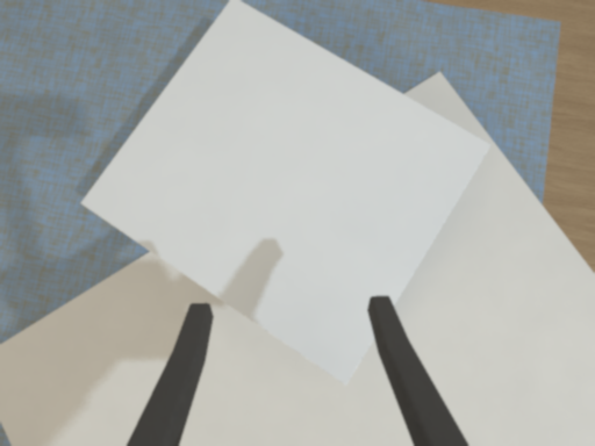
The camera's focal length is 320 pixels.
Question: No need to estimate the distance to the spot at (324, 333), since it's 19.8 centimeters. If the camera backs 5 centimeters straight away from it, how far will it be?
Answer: 24.8 centimeters

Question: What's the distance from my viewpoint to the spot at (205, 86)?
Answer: 22.2 centimeters

